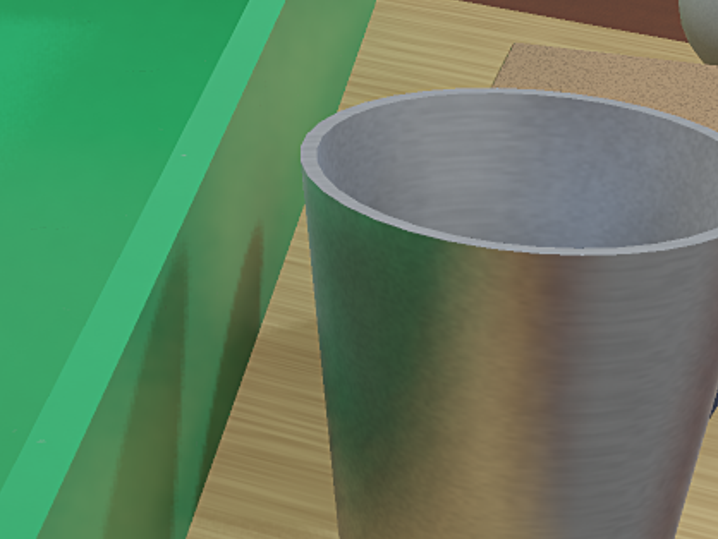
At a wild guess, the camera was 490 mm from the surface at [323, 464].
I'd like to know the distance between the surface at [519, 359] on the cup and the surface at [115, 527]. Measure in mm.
Around 75 mm.
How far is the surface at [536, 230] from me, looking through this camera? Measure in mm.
Around 535 mm.
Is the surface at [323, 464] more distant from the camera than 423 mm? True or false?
True.
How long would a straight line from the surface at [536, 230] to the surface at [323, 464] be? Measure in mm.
Around 75 mm.
